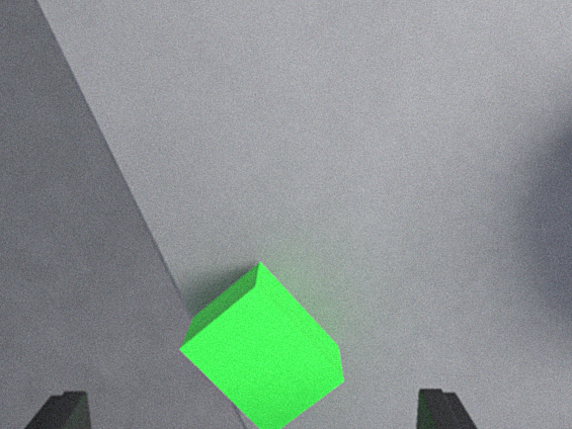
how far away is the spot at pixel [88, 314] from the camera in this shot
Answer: ~1020 mm.
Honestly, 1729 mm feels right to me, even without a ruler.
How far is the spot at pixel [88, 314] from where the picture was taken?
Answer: ~1020 mm.
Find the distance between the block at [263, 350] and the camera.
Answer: ~174 mm.
